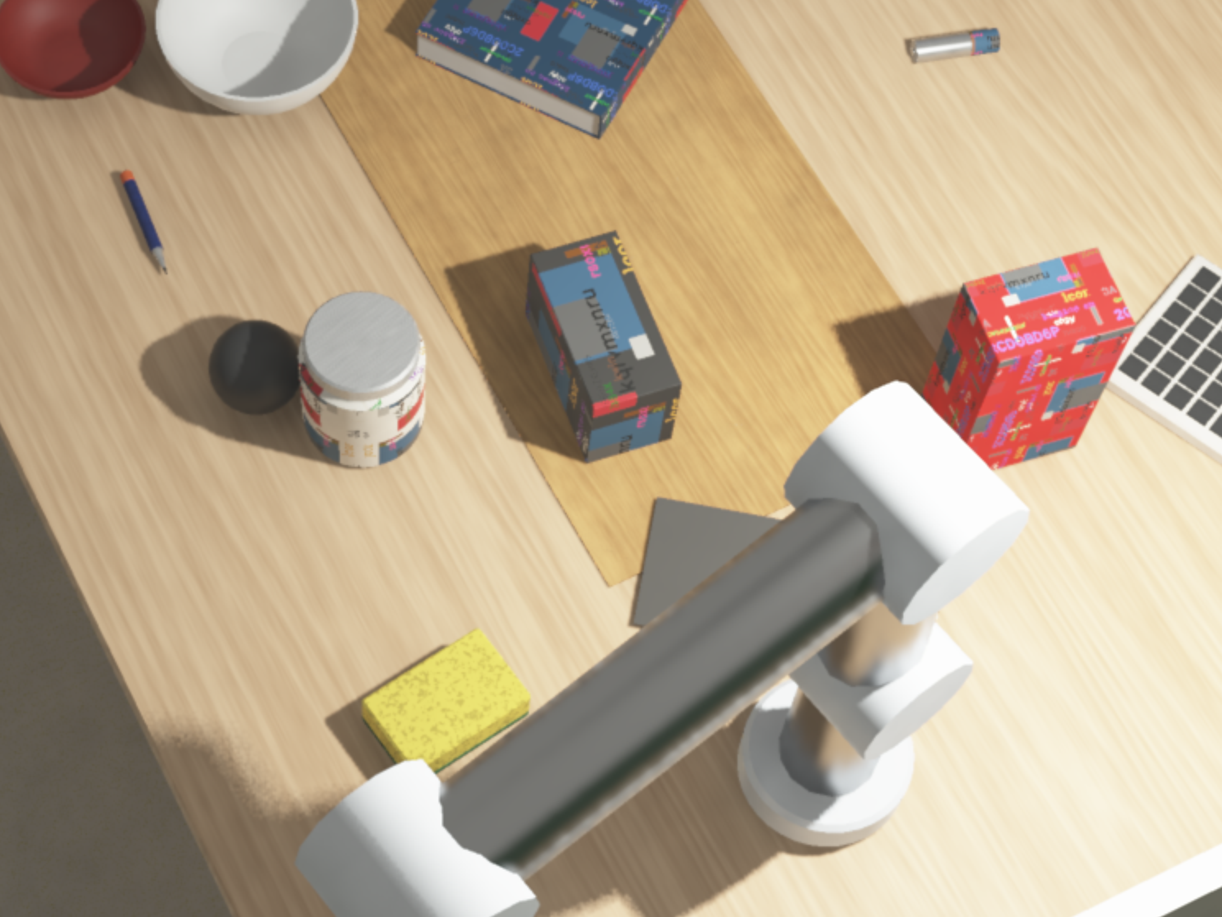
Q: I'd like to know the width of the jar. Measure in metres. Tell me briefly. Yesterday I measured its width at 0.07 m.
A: Edge to edge, the jar spans 0.07 m.
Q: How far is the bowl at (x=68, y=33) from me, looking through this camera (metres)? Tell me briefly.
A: Measured from the camera, the bowl at (x=68, y=33) is 1.64 m away.
